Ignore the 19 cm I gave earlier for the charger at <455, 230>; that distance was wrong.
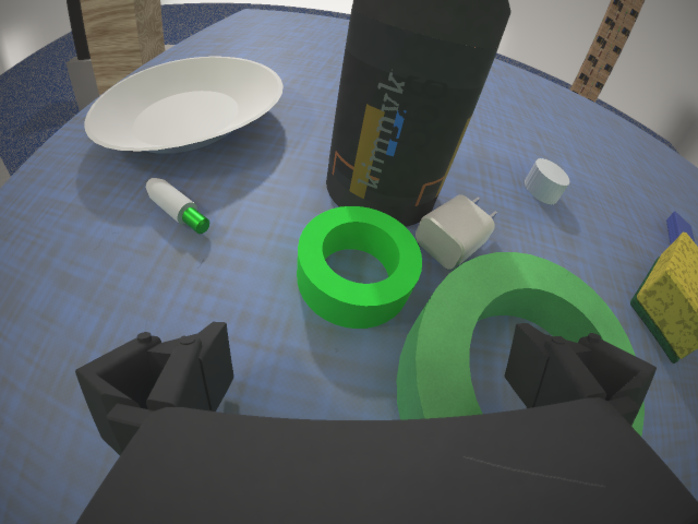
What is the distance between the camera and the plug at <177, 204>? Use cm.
15.1 cm

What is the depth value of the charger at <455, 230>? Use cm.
15.5 cm

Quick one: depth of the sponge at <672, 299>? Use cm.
14.3 cm

